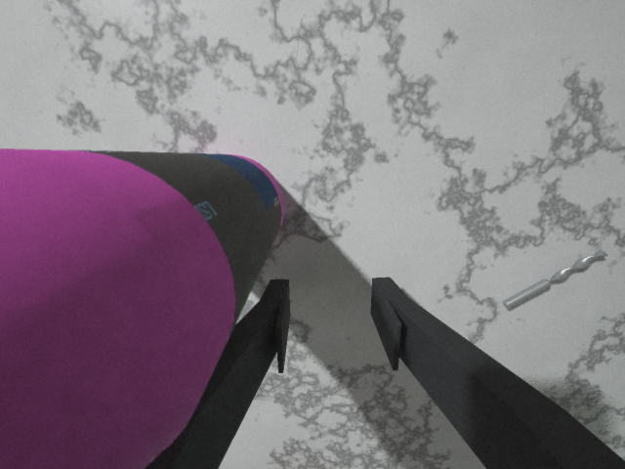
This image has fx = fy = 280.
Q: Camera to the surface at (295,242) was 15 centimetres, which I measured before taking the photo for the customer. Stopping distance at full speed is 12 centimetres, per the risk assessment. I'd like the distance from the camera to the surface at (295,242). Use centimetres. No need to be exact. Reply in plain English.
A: That's given as 15 centimetres.
